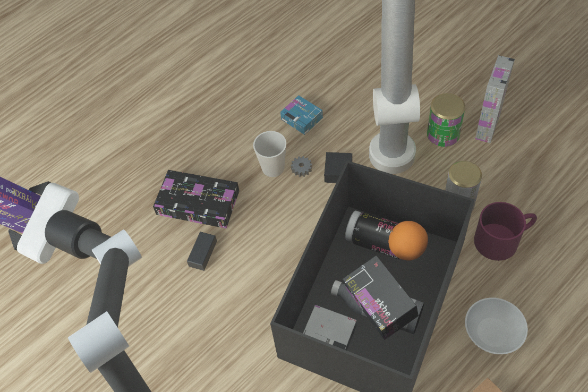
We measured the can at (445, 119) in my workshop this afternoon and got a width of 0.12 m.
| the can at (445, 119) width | 0.12 m |
